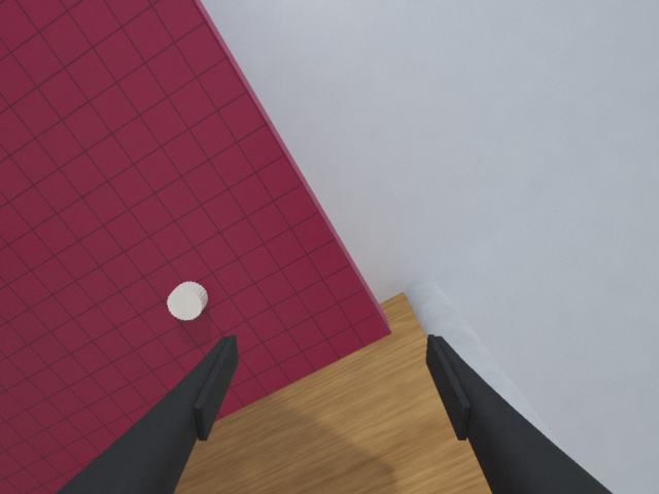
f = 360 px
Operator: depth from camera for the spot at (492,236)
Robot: Approximately 88.9 centimeters.
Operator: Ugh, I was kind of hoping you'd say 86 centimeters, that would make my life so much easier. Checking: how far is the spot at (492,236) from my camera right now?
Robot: Approximately 88.9 centimeters.
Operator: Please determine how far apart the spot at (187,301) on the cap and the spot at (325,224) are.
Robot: Approximately 10.3 centimeters.
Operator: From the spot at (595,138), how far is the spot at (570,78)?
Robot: Approximately 14.9 centimeters.
